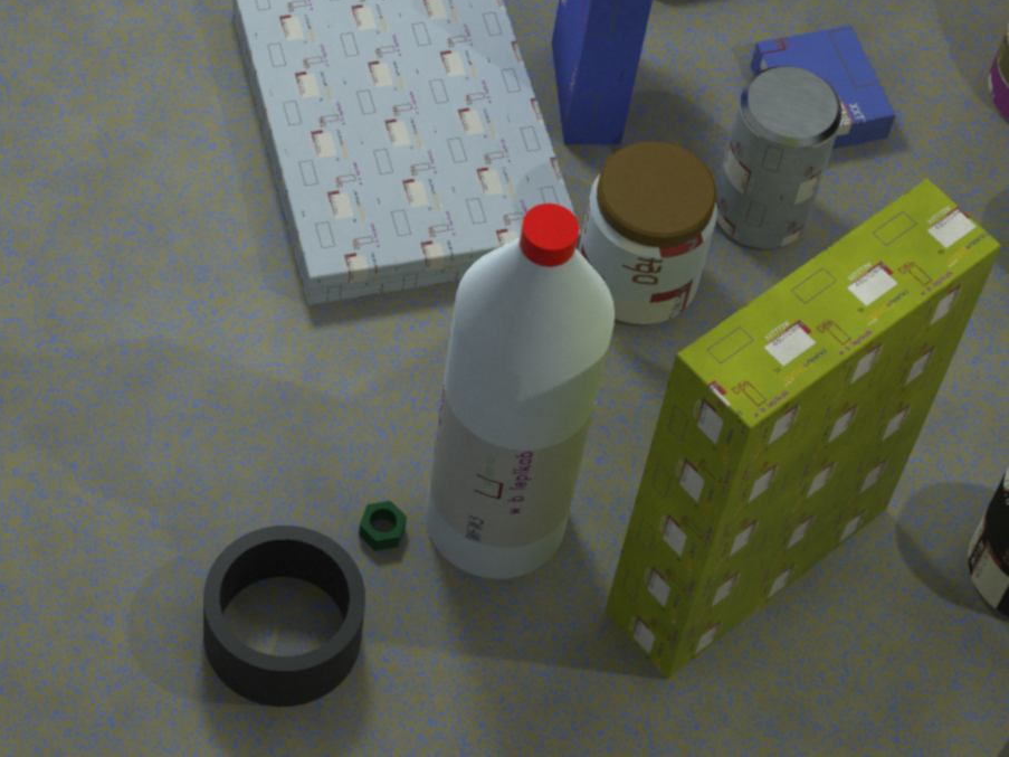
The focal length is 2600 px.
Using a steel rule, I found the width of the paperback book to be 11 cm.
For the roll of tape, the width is 9 cm.
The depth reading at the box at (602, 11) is 167 cm.
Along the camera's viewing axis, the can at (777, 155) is 166 cm out.
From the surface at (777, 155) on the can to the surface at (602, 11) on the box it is 15 cm.
